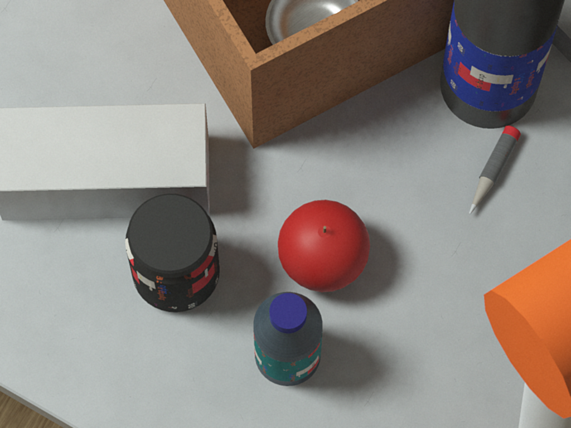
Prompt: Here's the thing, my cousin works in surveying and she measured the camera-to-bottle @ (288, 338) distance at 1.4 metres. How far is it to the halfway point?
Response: 0.7 metres

